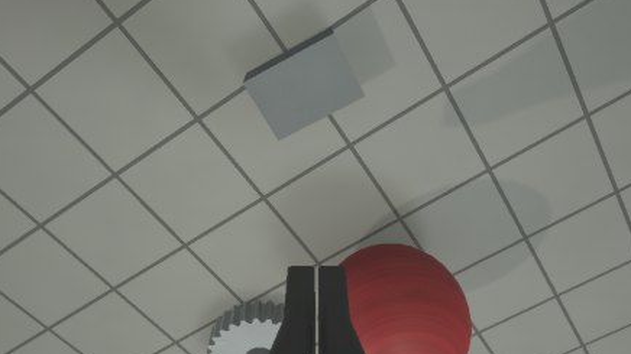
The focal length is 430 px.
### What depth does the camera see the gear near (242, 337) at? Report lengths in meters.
approximately 0.224 m

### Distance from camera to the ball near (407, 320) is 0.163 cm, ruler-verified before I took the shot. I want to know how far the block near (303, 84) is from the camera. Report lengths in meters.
approximately 0.161 m

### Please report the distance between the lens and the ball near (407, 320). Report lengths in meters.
Roughly 0.163 m. The 0.163 cm figure must have the wrong number or unit.

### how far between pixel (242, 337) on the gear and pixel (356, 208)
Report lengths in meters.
approximately 0.09 m

